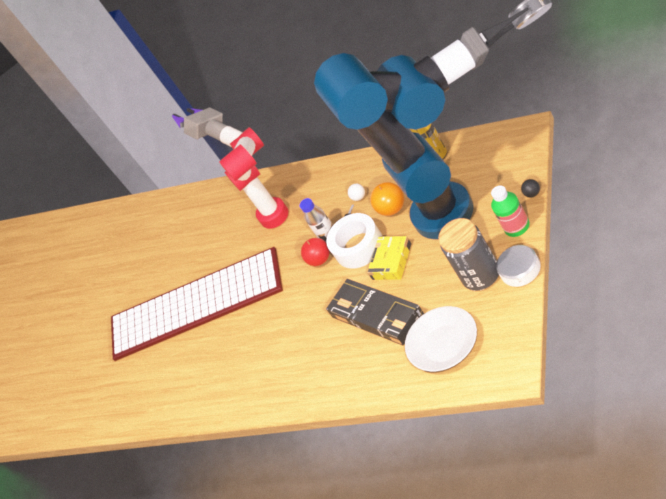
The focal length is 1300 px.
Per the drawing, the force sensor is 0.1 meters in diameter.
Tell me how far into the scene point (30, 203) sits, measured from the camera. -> 4.72 meters
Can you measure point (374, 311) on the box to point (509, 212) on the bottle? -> 0.35 meters
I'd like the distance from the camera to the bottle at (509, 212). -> 2.66 meters
